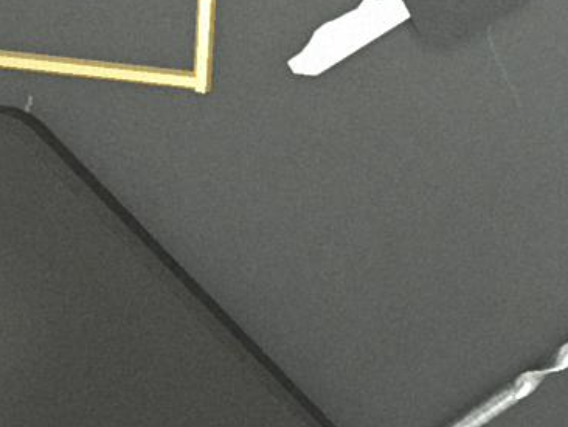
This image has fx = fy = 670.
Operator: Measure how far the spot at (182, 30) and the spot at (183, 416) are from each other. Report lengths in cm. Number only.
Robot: 8.2
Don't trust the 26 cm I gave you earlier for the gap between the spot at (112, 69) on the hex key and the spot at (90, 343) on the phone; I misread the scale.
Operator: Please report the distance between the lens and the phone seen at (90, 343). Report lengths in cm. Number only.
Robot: 14.1
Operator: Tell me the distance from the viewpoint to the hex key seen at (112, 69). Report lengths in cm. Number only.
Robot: 12.3
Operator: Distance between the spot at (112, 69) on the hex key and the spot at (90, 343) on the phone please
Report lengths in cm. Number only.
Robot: 5.7
